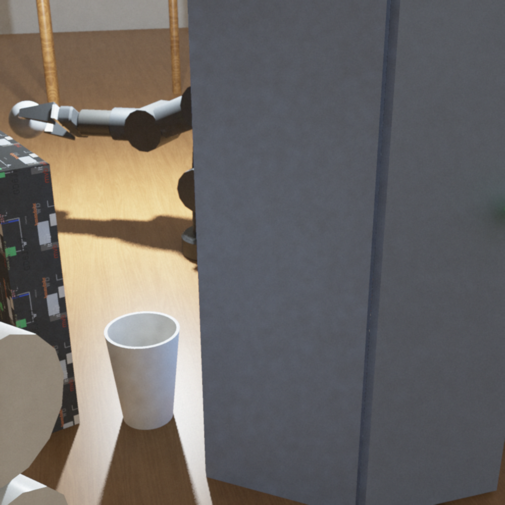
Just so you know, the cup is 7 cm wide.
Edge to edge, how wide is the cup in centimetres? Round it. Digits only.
7
